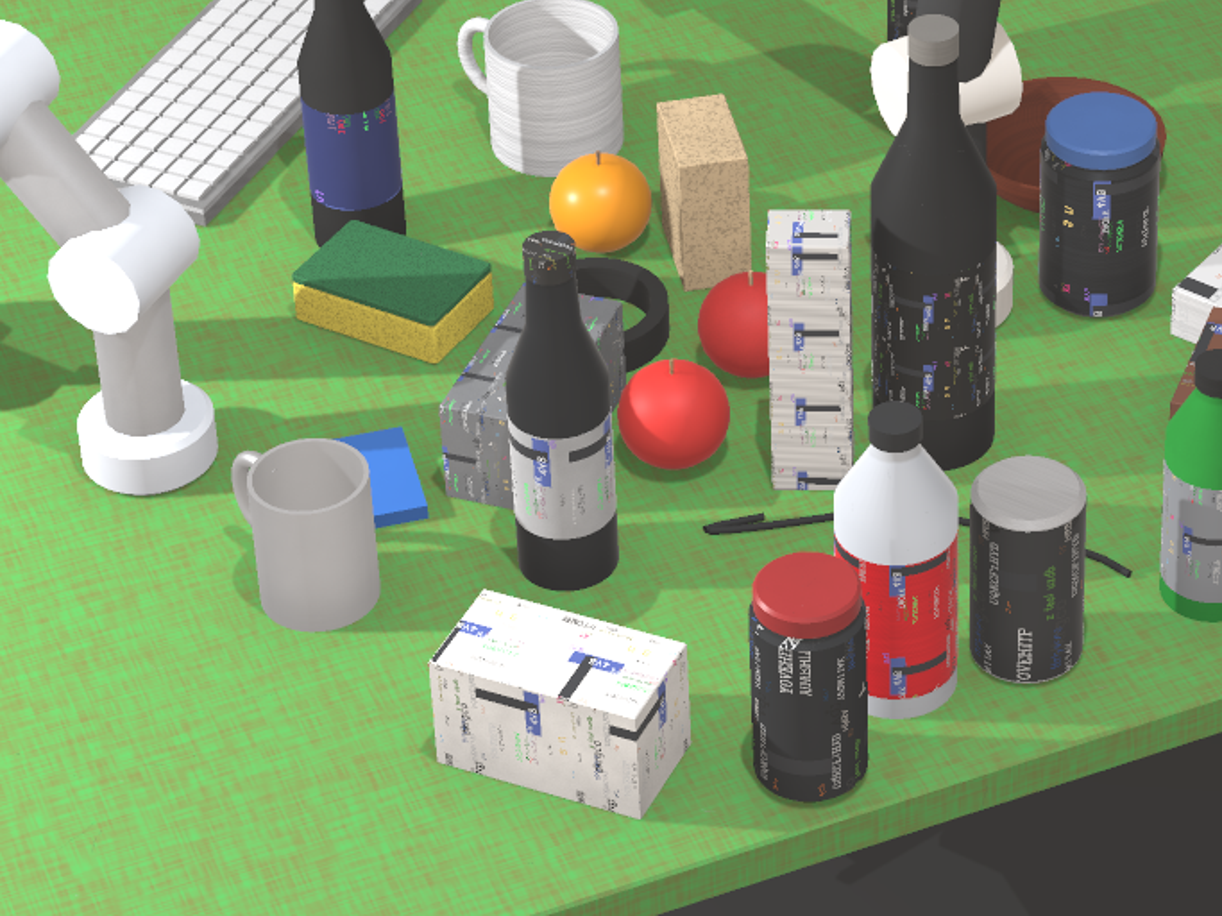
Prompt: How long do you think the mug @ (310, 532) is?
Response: around 0.11m

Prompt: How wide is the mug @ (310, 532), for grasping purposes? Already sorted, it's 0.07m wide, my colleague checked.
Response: 0.07m

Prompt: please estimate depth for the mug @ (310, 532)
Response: around 2.45m

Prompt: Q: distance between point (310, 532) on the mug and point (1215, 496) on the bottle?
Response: around 0.53m

